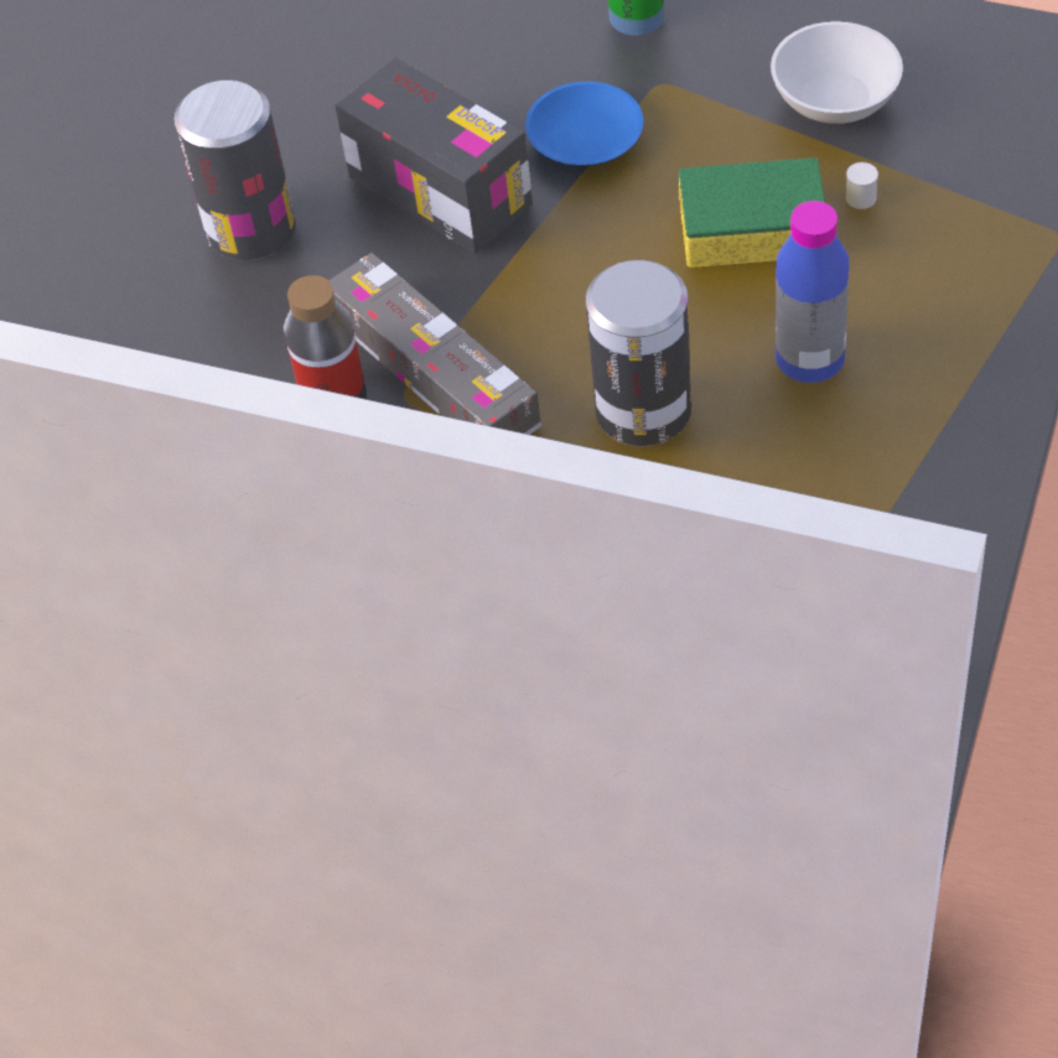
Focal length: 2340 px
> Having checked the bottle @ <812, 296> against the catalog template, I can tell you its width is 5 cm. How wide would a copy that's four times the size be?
20 cm
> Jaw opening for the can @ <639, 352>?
approx. 7 cm
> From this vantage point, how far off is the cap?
approx. 178 cm
